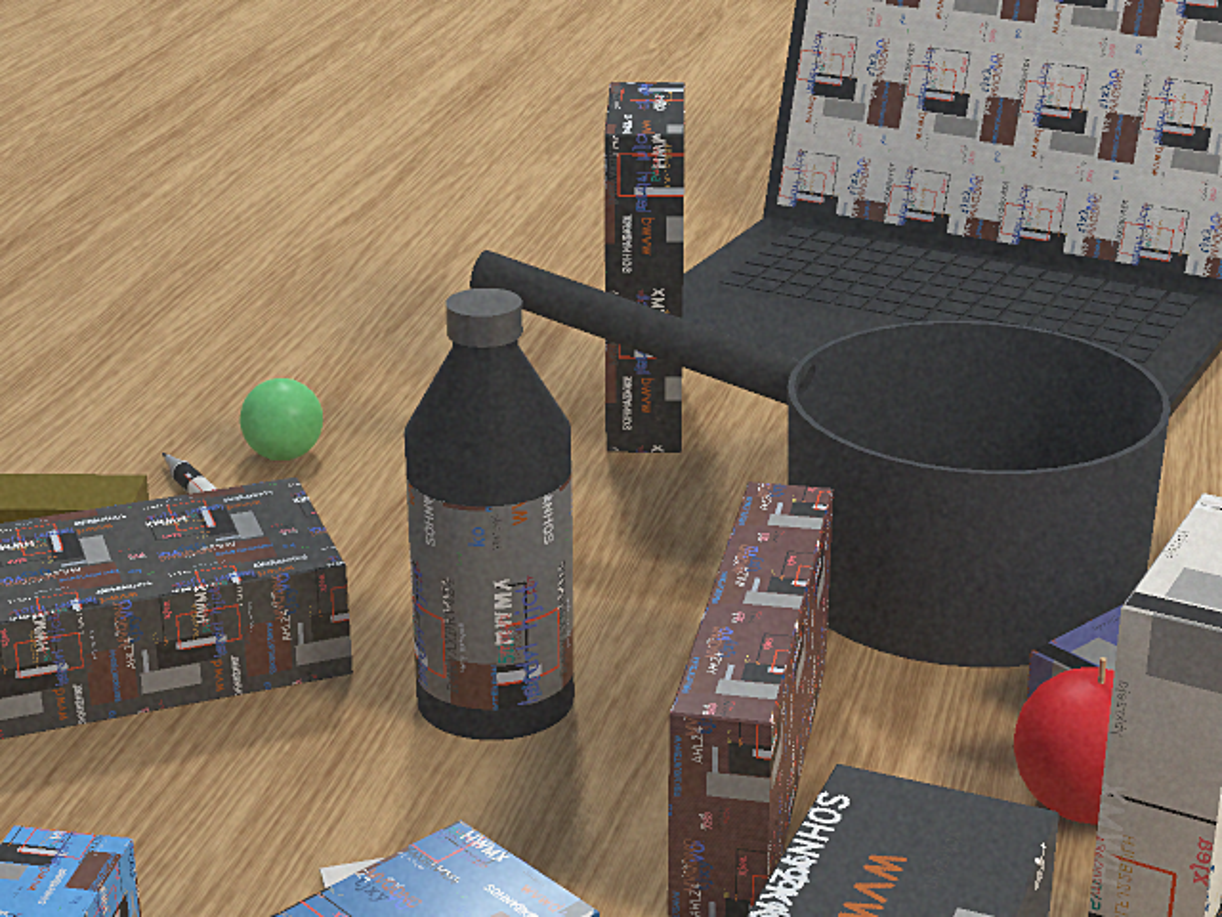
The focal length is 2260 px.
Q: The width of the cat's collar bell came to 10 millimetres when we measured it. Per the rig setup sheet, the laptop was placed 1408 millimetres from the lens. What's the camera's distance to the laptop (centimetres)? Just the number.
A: 140.8
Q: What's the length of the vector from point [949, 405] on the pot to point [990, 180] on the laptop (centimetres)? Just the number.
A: 34.1
